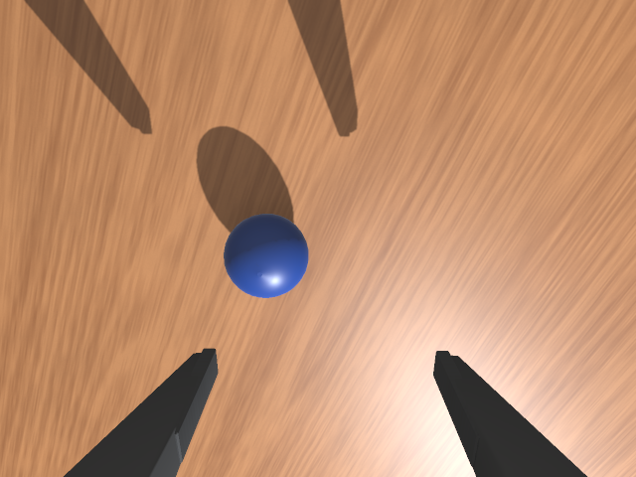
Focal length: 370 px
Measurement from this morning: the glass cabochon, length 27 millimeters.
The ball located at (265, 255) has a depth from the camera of 166 millimeters.
